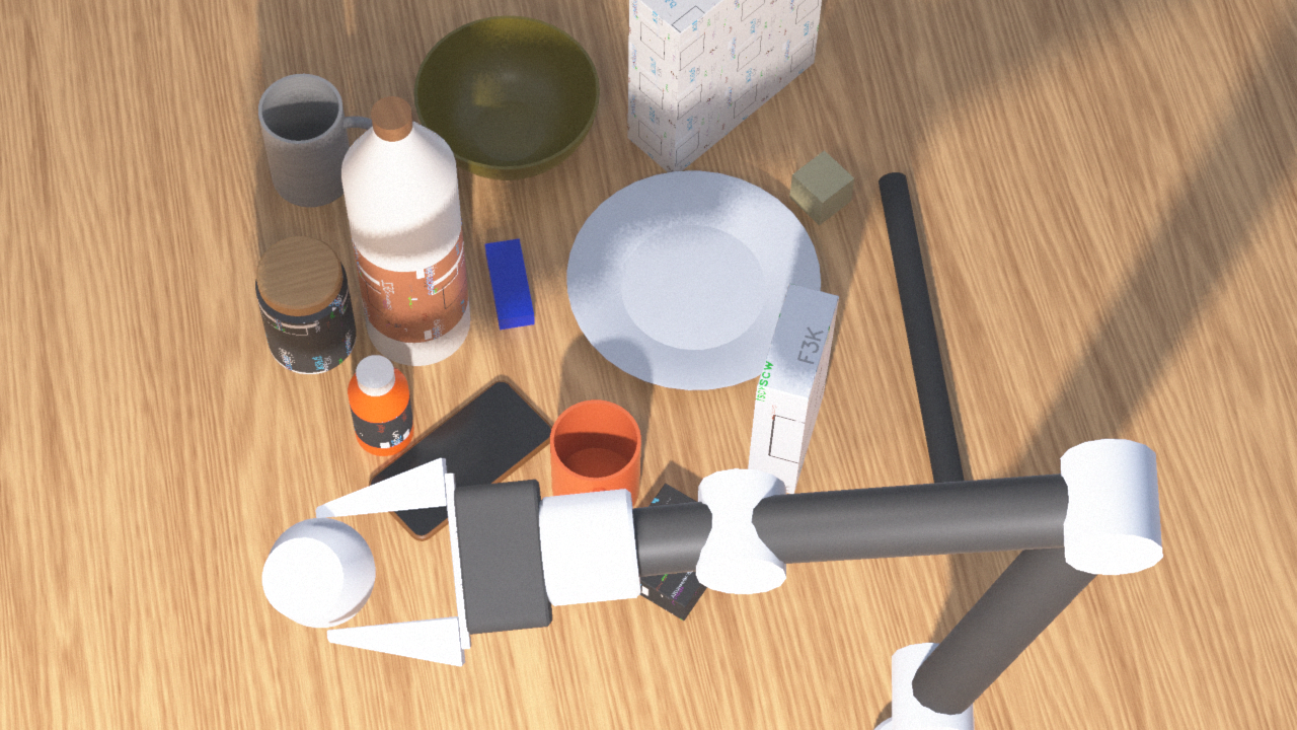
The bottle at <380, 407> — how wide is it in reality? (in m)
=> 0.05 metres
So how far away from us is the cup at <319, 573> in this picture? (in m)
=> 1.64 metres
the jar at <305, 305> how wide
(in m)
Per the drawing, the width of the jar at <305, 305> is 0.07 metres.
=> 0.07 metres
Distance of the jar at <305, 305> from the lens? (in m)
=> 1.98 metres
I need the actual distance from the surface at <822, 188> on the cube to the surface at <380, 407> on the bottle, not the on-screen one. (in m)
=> 0.42 metres
